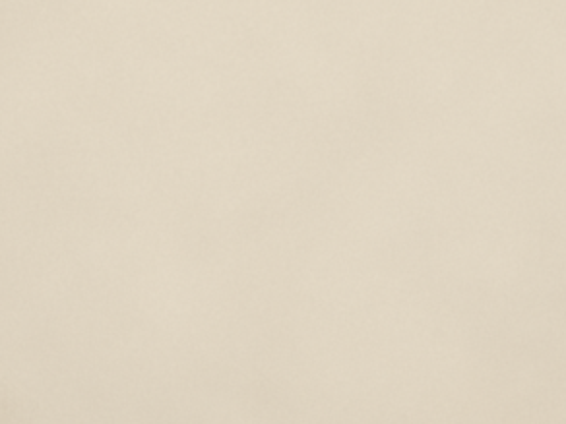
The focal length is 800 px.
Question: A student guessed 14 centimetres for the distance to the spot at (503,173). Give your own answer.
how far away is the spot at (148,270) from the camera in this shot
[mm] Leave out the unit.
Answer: 184

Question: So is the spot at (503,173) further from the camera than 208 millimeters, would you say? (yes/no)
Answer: No.

